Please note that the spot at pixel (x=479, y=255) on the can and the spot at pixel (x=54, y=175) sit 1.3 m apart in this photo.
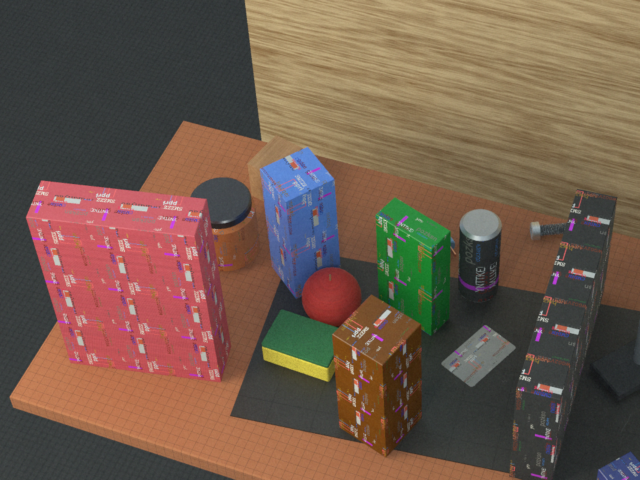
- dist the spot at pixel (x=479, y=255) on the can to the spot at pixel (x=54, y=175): 1.3 m
